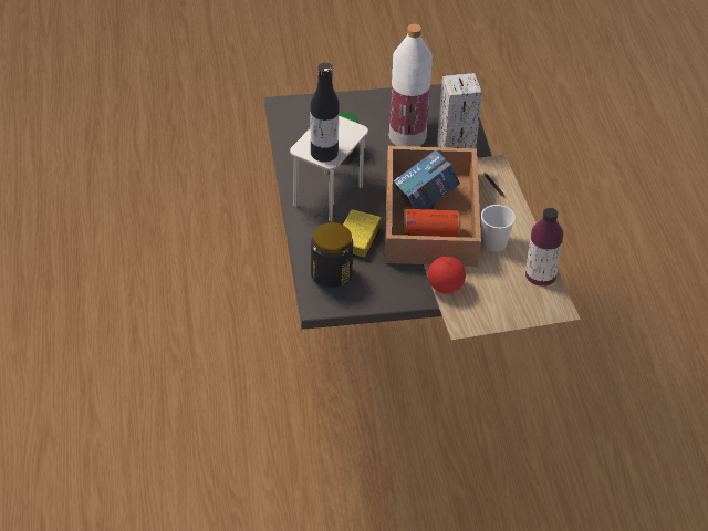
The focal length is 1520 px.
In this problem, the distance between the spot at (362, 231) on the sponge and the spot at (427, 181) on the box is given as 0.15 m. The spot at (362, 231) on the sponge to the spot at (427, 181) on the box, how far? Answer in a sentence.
The straight-line distance between the spot at (362, 231) on the sponge and the spot at (427, 181) on the box is 0.15 m.

